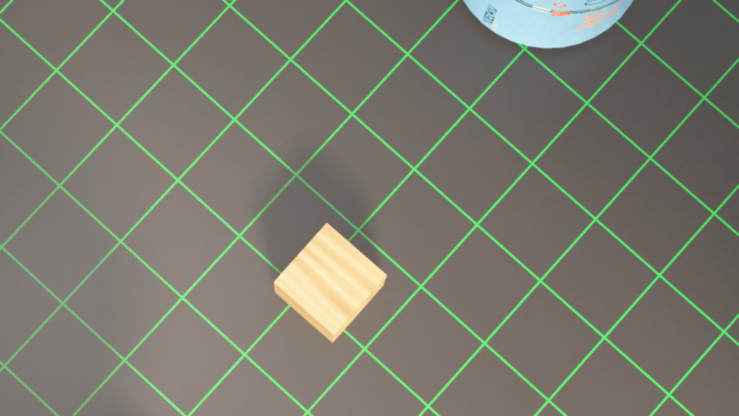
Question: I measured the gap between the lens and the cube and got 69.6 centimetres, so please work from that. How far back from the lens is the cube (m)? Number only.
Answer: 0.696

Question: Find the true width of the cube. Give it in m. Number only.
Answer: 0.033

